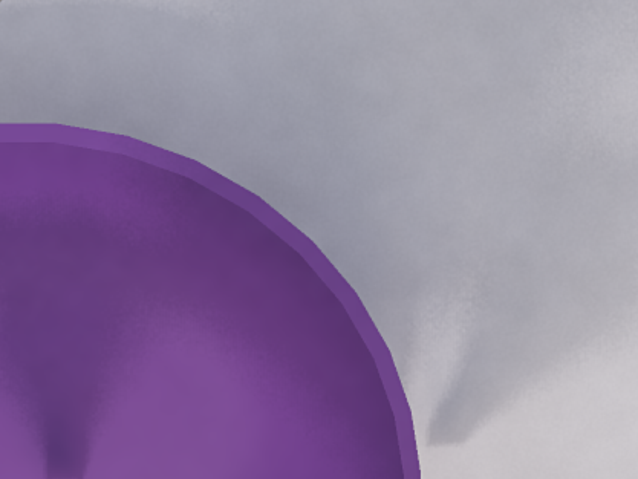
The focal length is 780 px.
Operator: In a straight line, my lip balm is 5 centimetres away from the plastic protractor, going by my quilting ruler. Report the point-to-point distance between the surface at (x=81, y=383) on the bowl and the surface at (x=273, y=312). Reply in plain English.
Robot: It comes to 4.3 centimetres.
